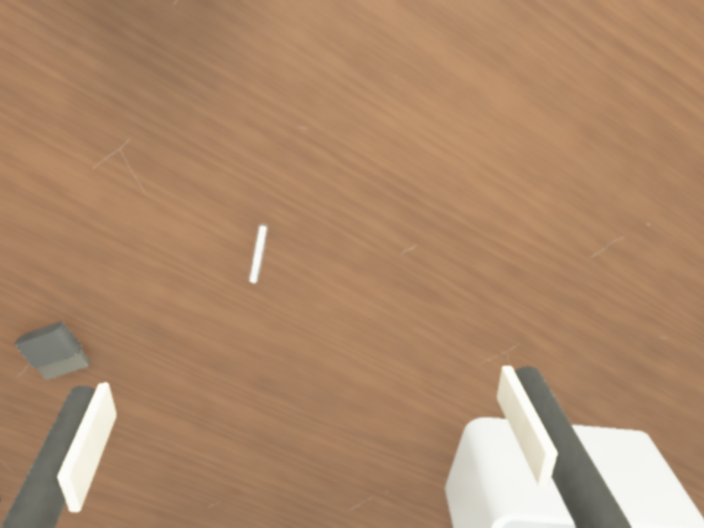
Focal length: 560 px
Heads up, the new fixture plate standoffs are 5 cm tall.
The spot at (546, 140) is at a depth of 26 cm.
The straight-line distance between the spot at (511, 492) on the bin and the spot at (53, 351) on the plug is 25 cm.
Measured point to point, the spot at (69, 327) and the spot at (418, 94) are 22 cm apart.
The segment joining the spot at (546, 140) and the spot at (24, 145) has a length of 24 cm.
